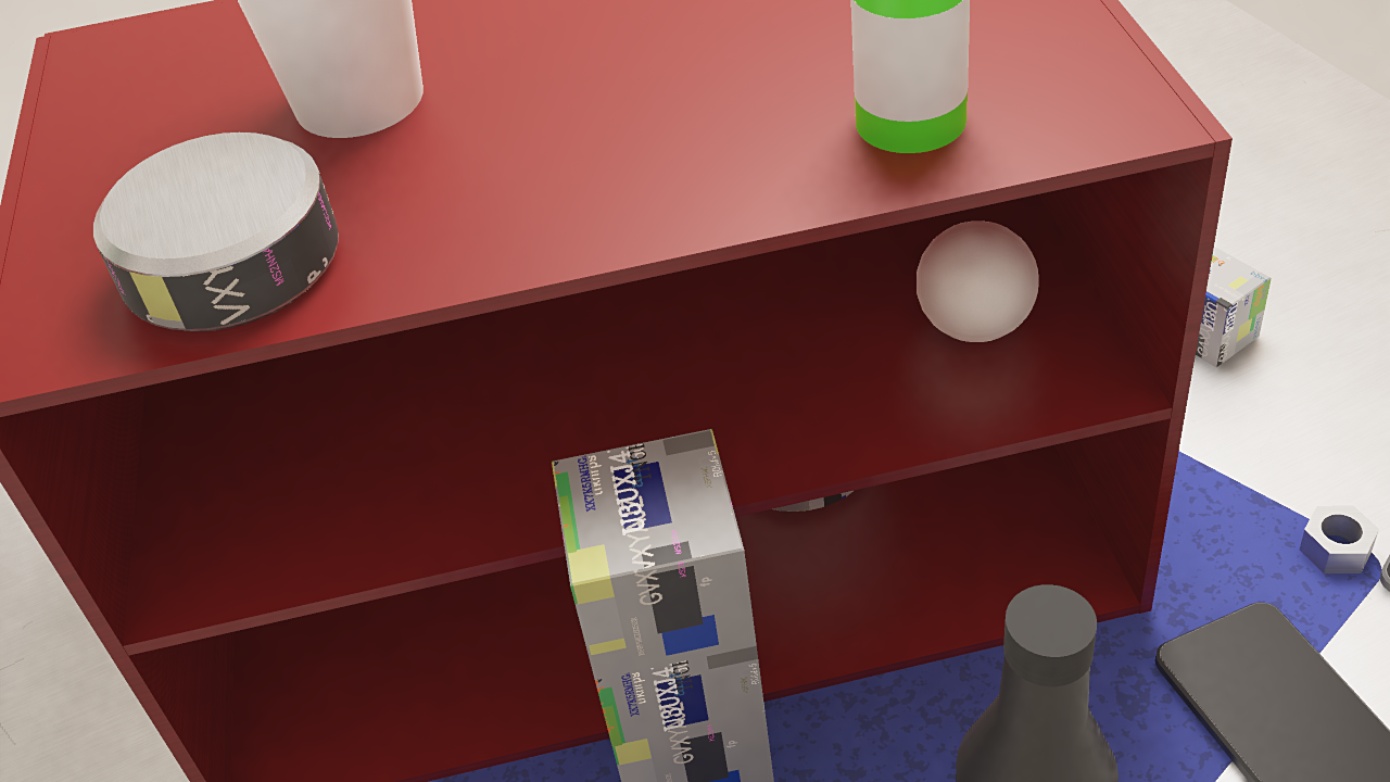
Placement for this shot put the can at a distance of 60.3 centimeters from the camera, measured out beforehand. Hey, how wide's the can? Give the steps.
Depth = 60.3 cm (from the question)
Edges: (107, 268), (327, 195)
Span in the image = sqrt((327 - 107)**2 + (268 - 195)**2) = 232 px
Focal length ~ 1520 px
True span = depth * span in the image / focal length = 60.3 * 232 / 1520 = 9.2 cm
